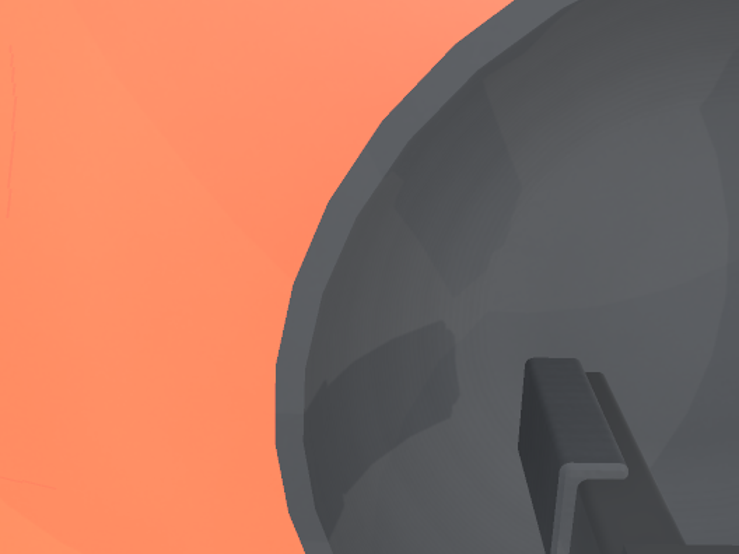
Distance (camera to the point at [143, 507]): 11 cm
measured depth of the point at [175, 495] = 10.9 cm
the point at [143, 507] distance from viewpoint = 11 cm
